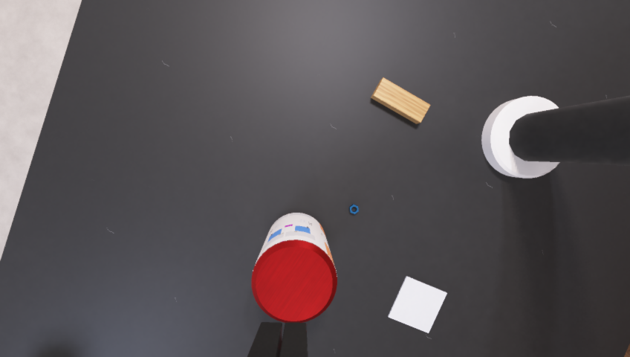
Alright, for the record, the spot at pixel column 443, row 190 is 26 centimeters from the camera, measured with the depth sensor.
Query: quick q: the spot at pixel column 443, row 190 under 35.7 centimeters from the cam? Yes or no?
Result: yes
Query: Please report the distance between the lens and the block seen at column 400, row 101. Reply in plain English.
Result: That's 24.3 centimeters.
